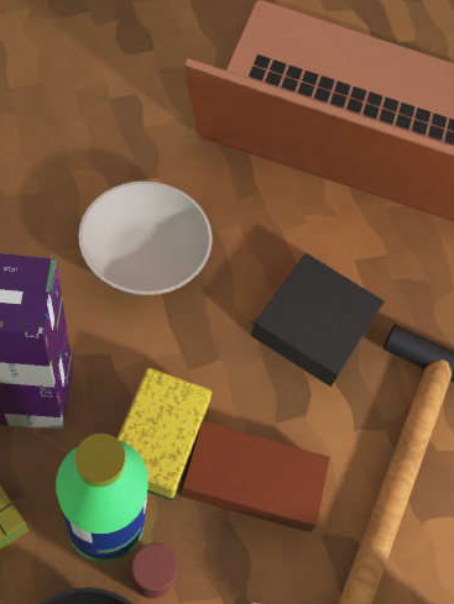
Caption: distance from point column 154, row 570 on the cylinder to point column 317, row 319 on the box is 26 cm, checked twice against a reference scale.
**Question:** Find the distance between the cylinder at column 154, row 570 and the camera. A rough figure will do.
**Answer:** Approximately 60 cm.

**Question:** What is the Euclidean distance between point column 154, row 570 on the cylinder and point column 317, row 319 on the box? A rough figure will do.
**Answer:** 26 cm.

